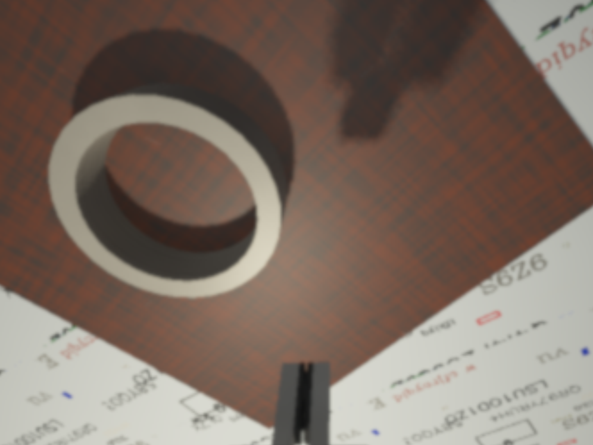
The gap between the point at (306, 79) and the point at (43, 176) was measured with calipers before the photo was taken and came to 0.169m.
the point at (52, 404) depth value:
0.364m
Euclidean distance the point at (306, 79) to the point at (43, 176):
0.169m
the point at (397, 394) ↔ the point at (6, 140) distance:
0.332m
